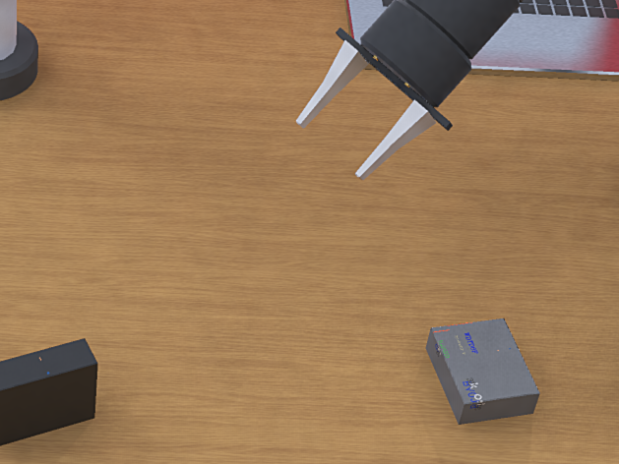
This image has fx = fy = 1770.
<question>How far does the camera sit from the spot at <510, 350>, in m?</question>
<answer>1.53 m</answer>
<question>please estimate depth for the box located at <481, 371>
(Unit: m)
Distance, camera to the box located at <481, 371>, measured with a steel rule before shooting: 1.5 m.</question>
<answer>1.5 m</answer>
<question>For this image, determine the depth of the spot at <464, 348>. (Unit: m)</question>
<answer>1.52 m</answer>
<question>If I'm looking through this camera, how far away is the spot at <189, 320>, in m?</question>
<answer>1.54 m</answer>
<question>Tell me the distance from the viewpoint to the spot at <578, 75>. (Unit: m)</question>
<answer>1.84 m</answer>
